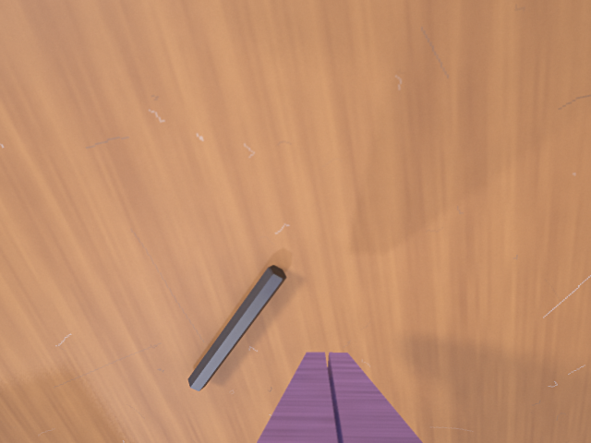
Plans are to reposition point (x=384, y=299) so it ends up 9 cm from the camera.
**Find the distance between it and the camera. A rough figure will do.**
Depth: 12 cm.

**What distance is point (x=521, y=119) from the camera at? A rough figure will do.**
10 cm from the camera.

